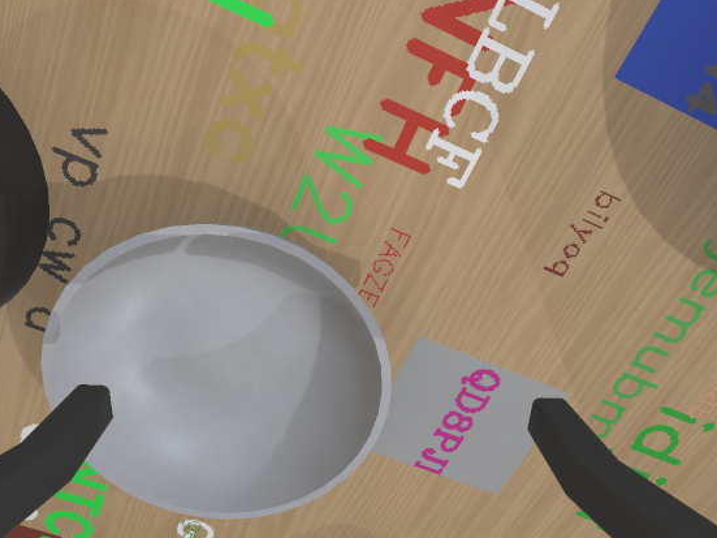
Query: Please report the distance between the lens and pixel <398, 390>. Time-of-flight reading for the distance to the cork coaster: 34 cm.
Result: Roughly 19.5 cm from the viewpoint.
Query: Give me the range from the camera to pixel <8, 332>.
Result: The depth is 17.3 cm.
